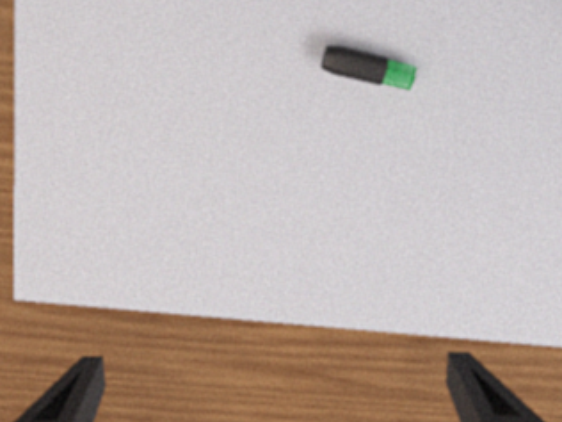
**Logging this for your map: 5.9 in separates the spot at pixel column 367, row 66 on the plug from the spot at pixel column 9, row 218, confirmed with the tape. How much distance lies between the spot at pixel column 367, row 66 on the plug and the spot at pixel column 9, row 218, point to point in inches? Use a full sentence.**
As the crow flies, the spot at pixel column 367, row 66 on the plug to the spot at pixel column 9, row 218 is 5.9 in.

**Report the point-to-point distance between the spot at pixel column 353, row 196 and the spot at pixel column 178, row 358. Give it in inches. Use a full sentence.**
As the crow flies, the spot at pixel column 353, row 196 to the spot at pixel column 178, row 358 is 4 in.

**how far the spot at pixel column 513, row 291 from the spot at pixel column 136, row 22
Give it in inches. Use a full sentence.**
A straight line from the spot at pixel column 513, row 291 to the spot at pixel column 136, row 22 would be 7.3 in long.

